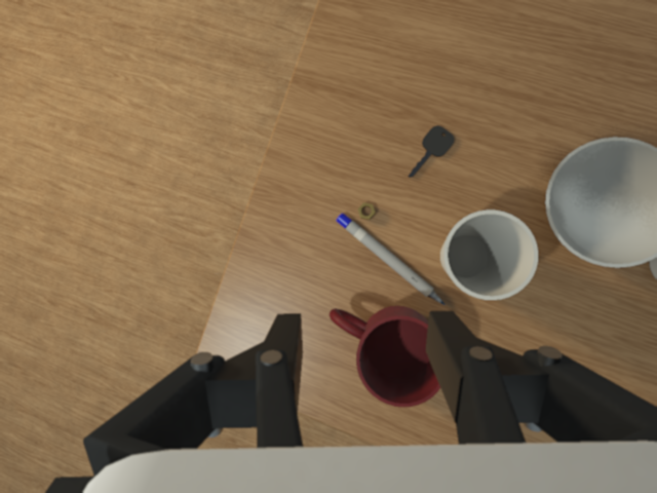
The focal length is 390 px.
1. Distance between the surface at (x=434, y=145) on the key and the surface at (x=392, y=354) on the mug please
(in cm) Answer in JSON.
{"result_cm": 22.1}
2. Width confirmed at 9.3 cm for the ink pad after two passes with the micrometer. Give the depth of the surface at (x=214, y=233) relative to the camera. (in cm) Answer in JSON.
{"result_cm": 118.1}
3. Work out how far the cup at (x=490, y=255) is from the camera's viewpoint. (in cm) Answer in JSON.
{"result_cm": 38.3}
